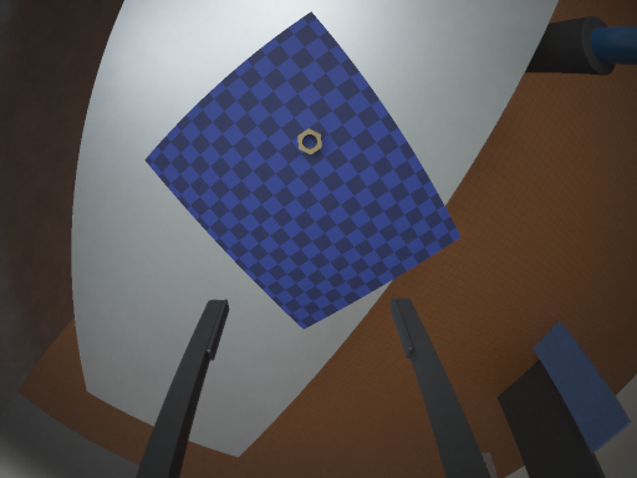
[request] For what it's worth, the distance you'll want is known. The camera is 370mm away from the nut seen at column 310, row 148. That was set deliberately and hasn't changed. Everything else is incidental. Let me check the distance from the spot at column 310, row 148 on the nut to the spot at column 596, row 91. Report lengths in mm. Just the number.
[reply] 1611
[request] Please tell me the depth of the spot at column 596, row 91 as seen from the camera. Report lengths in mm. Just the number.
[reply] 910
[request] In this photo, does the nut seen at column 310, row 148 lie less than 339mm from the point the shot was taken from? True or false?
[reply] false
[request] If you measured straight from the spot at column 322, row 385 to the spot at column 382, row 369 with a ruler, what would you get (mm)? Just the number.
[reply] 394
